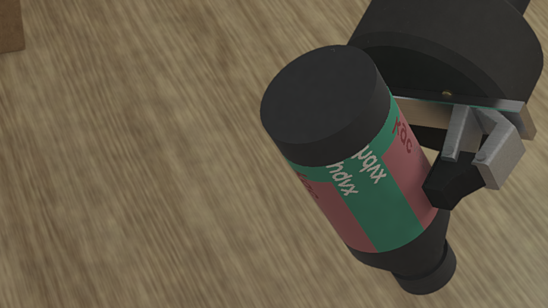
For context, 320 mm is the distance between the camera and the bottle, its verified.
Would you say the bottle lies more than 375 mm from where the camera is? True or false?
False
